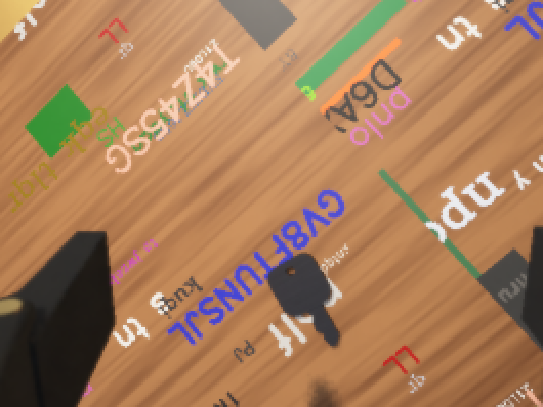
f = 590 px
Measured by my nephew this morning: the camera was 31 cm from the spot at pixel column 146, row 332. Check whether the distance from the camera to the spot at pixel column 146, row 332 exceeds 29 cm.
Yes
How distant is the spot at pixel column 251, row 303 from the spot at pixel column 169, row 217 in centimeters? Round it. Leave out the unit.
6
